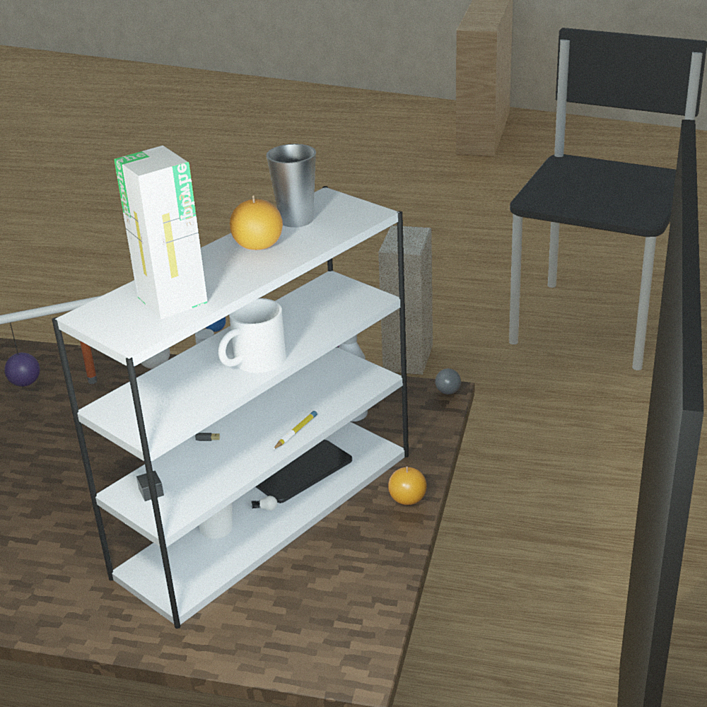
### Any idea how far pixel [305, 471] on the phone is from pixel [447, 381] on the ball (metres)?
0.33 m

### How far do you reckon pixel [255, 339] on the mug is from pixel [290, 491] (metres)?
0.35 m

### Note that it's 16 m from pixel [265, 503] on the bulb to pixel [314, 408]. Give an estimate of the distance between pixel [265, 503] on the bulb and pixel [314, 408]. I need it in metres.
That 16 m doesn't fit this picture. I'd estimate 0.17 m.

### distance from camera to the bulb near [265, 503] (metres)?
1.77 m

